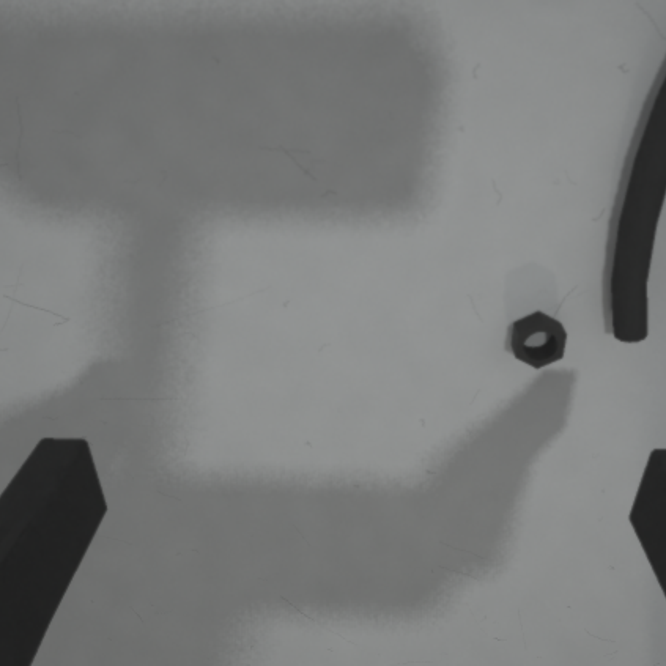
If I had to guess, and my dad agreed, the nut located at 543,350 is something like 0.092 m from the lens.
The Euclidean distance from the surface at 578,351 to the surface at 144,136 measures 0.096 m.
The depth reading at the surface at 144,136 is 0.105 m.
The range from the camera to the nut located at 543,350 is 0.119 m.
